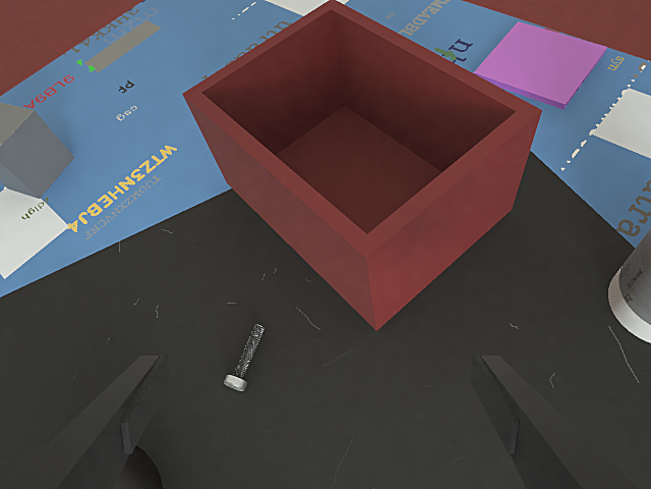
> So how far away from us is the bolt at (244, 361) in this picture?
246 millimeters.
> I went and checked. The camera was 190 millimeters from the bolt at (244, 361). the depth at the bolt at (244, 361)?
190 millimeters.
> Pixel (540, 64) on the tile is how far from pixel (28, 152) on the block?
277 millimeters.
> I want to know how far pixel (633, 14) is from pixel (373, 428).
1608 millimeters.
